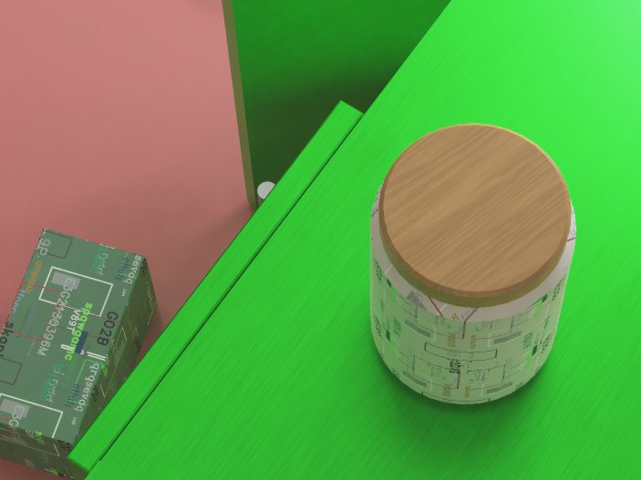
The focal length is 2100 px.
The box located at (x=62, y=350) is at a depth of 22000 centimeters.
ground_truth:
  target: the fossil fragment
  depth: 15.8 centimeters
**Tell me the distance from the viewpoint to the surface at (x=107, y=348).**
about 124.2 centimeters

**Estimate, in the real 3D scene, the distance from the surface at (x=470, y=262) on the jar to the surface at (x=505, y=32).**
about 22.8 centimeters

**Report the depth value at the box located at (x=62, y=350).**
About 124.2 centimeters, going by the photo. Is 22000 centimeters a typo?

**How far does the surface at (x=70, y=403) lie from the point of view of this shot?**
about 122.8 centimeters

